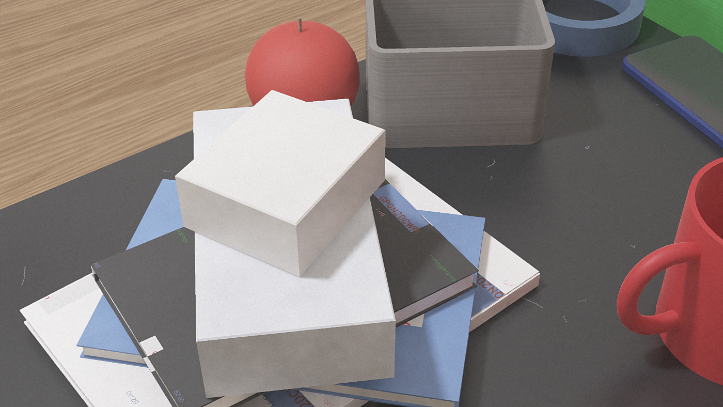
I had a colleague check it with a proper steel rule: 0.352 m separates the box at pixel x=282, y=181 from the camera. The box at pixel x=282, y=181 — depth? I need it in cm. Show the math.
Depth = 35.2 cm, as given
No estimate is needed, so the answer is 35.2 cm.
